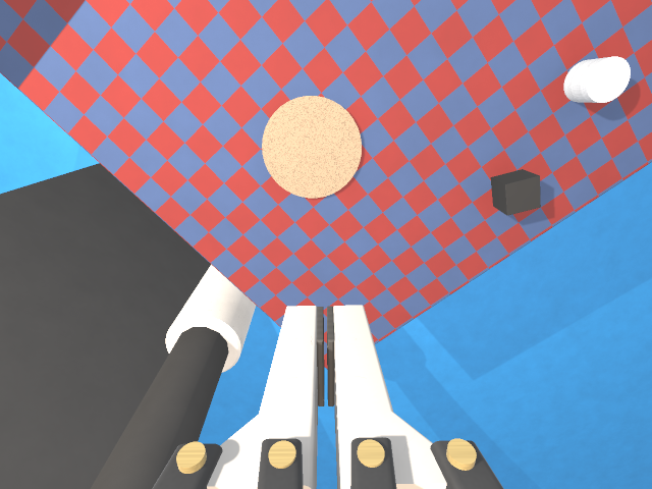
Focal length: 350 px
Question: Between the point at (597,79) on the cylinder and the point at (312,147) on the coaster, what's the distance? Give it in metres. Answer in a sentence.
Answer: The straight-line distance between the point at (597,79) on the cylinder and the point at (312,147) on the coaster is 0.252 m.

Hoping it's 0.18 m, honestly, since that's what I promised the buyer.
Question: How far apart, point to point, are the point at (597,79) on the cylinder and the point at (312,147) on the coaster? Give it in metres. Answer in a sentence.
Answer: Going straight from the point at (597,79) on the cylinder to the point at (312,147) on the coaster covers 0.252 m.

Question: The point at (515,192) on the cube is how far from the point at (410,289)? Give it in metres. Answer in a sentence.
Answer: The segment joining the point at (515,192) on the cube and the point at (410,289) has a length of 0.154 m.

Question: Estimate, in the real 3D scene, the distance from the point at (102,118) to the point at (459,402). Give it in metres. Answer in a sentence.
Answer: In the real scene, the point at (102,118) and the point at (459,402) are separated by 1.494 m, point to point.

